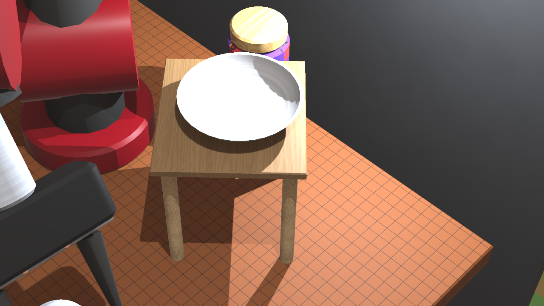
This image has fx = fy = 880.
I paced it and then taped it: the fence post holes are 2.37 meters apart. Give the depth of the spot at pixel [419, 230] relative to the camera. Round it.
0.86 meters

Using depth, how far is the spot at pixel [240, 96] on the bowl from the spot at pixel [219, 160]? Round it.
0.07 meters

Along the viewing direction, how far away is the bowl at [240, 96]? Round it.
0.78 meters

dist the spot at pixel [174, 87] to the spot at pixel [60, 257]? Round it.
0.2 meters

